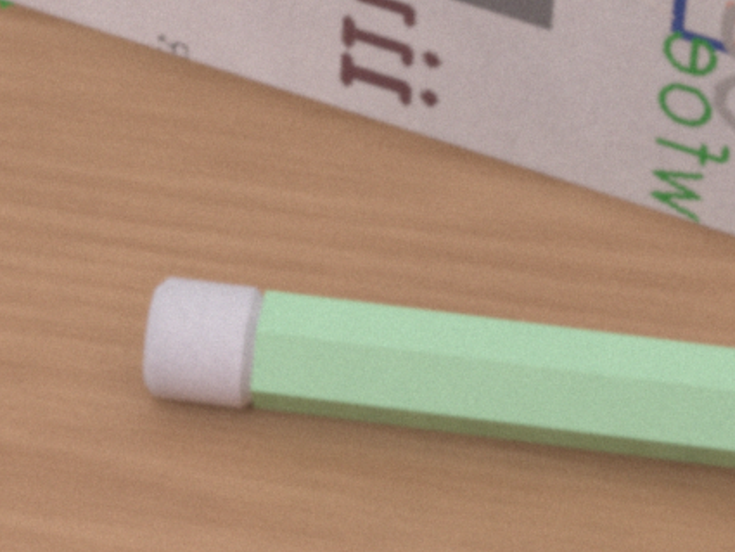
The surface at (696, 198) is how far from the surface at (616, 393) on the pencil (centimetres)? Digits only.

3.4

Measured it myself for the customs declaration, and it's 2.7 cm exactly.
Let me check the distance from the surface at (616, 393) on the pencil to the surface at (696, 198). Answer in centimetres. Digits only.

2.7

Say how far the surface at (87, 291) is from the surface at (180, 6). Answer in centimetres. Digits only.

2.8

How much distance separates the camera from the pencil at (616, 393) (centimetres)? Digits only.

37.5

